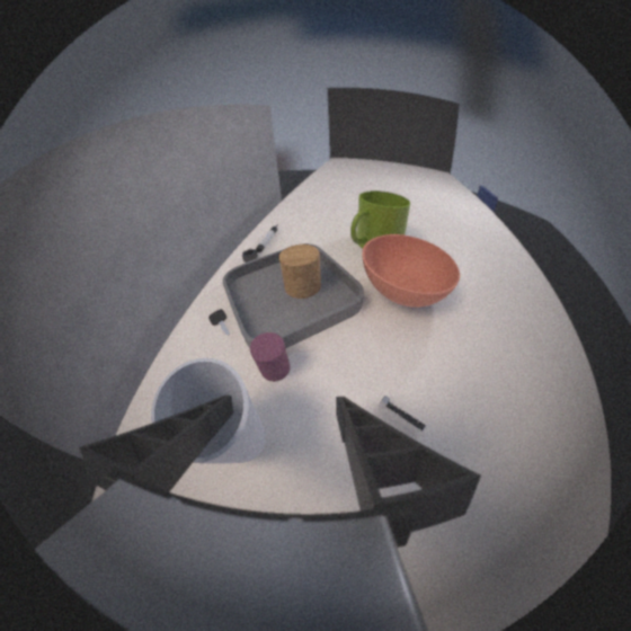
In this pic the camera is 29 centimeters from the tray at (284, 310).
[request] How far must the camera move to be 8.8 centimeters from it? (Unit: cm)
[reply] 20.2 centimeters
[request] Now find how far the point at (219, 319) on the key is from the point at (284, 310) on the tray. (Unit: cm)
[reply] 9 centimeters
